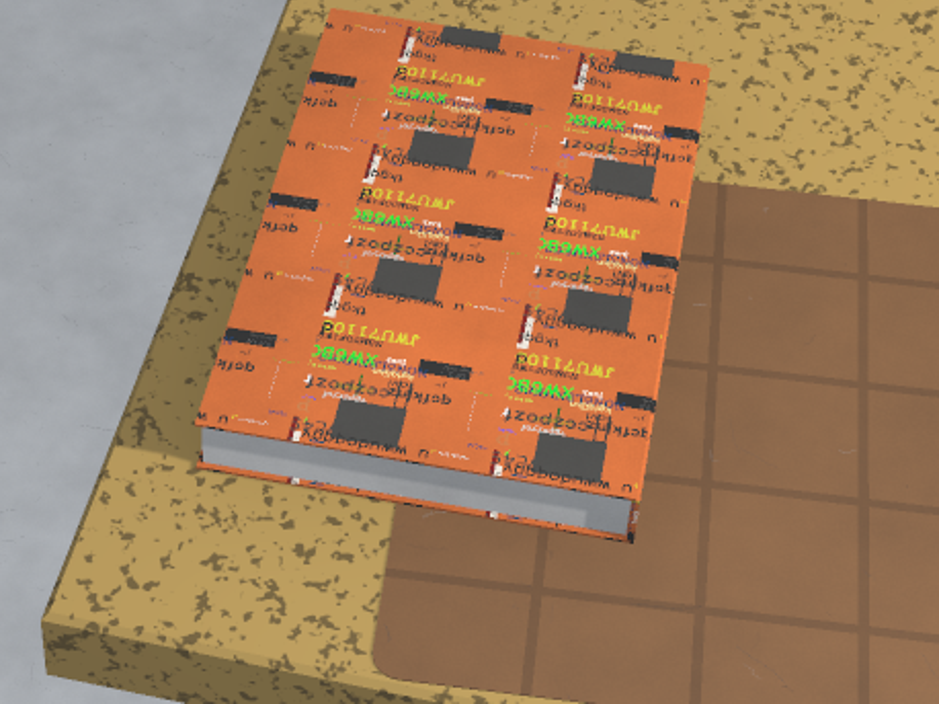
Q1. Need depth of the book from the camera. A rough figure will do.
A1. 78 cm

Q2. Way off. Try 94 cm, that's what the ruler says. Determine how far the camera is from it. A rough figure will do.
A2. 94 cm

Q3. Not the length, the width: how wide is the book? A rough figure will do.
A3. 15 cm

